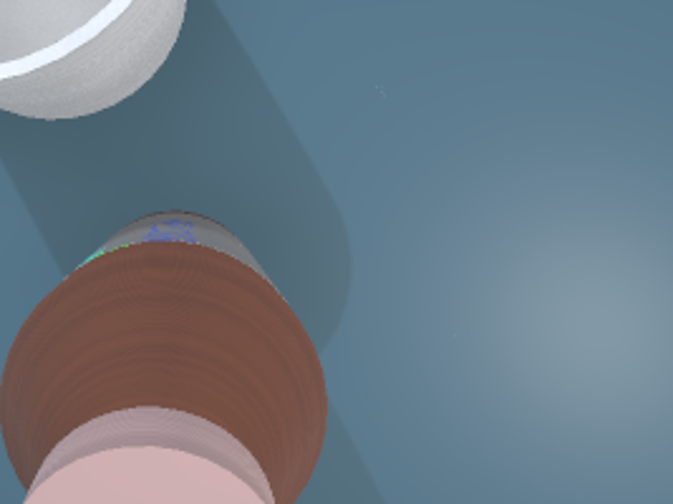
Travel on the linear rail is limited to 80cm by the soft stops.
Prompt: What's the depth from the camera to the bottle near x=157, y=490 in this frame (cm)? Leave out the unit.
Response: 7.3

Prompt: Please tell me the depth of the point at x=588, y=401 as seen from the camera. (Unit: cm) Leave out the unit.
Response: 28.6

